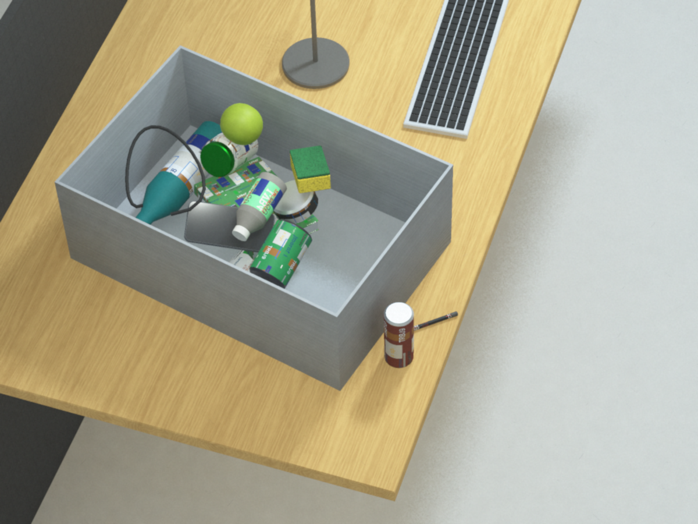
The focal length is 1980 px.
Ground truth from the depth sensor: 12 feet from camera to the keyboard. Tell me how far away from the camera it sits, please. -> 12 feet
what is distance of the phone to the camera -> 10.8 feet
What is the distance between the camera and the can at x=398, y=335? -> 10.4 feet
